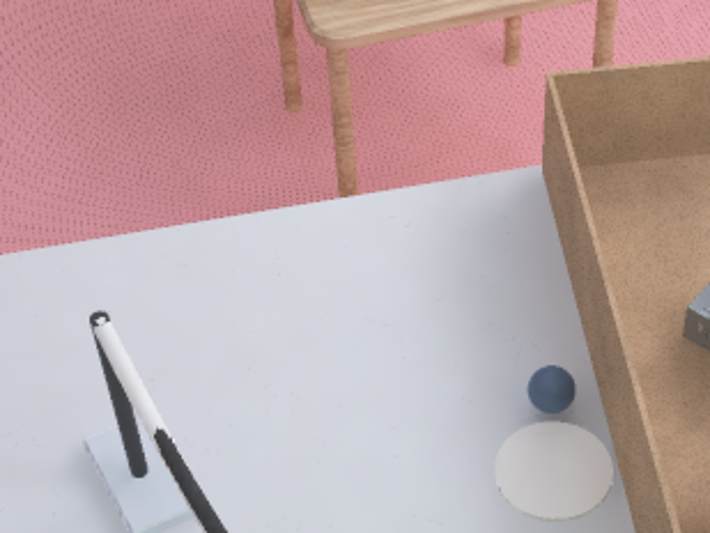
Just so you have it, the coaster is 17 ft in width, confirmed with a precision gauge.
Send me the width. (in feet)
About 0.3 ft, going by the photo. Is 17 ft a typo?
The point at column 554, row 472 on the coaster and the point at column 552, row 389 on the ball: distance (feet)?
0.2 ft.
